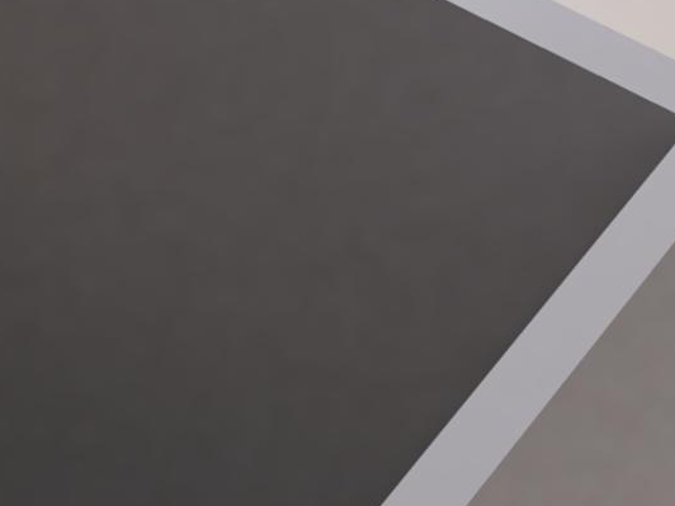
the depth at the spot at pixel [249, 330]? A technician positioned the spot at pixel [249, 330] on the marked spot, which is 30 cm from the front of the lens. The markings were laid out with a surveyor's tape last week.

30 cm

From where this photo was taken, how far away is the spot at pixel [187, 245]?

roughly 29.6 cm

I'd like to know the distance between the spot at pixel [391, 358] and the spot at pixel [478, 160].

roughly 3.9 cm

